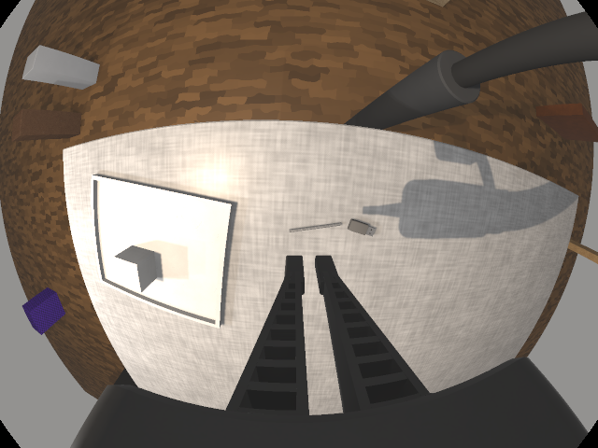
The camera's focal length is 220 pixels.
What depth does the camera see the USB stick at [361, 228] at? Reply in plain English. I'd say 291 millimetres.
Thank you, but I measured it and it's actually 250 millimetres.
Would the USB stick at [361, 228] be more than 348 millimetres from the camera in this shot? no
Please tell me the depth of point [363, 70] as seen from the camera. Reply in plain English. The camera is 836 millimetres from point [363, 70].
